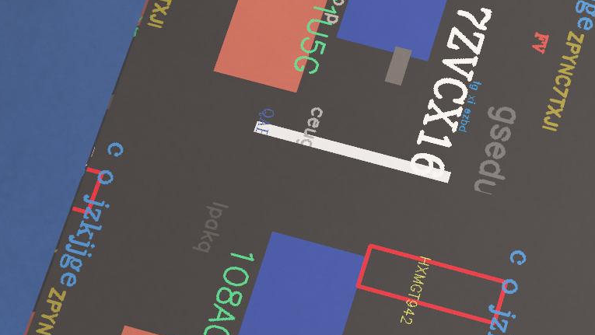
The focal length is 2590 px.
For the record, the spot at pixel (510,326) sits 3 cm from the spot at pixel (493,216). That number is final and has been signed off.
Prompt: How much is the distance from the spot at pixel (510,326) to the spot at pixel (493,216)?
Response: You said it's 3 cm.

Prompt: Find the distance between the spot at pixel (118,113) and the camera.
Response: It's 67 cm away.

